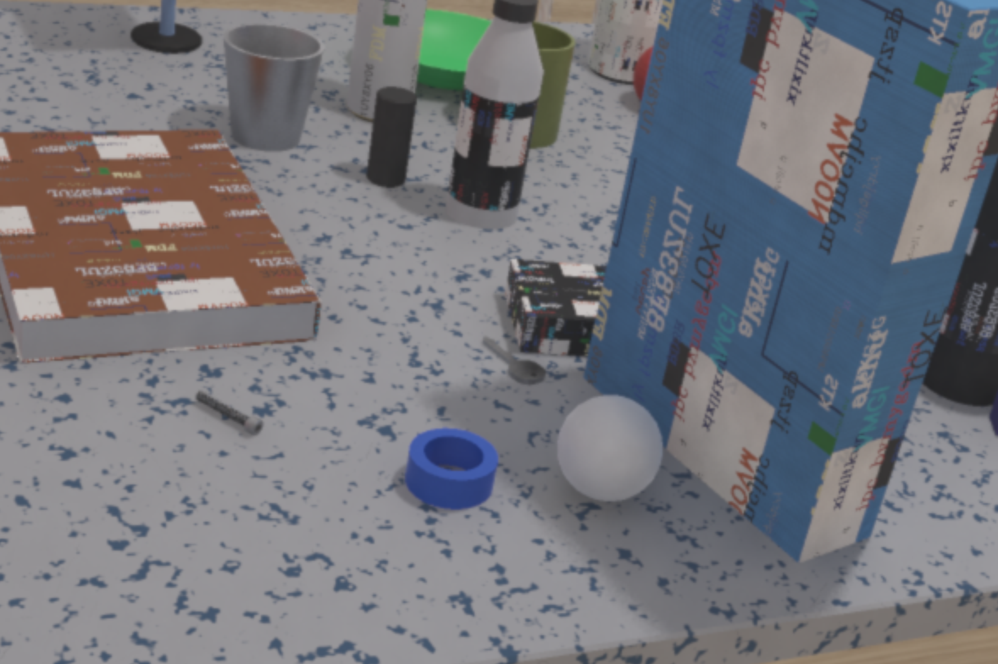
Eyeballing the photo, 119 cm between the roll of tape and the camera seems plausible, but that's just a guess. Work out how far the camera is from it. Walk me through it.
Actual span ≈ 4.6 cm
Edge pixels: (406, 461), (493, 475)
Span in pixels = sqrt((493 - 406)^2 + (475 - 461)^2) = 88 px
Focal length ≈ 1540 px
Distance = focal length * actual span / span in pixels = 1540 * 4.6 / 88 = 80.5 cm
